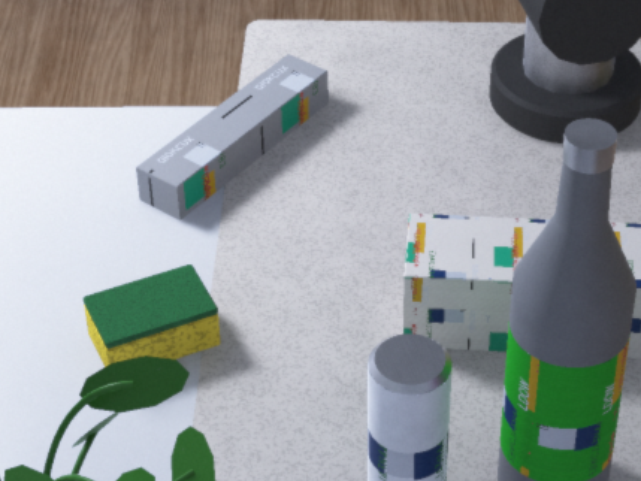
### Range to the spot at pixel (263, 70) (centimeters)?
around 150.8 cm

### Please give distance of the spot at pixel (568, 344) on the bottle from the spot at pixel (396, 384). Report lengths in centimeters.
around 11 cm

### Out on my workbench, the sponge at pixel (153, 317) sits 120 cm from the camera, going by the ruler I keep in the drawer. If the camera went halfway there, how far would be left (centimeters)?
60 cm

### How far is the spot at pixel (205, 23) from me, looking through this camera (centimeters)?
around 283.9 cm

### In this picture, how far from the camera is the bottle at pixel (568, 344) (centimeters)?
around 98.8 cm

